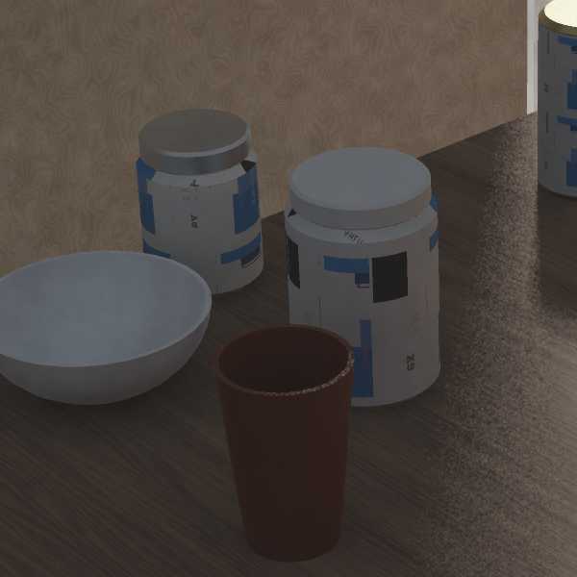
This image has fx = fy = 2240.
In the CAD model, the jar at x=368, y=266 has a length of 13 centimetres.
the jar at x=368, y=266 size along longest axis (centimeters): 13
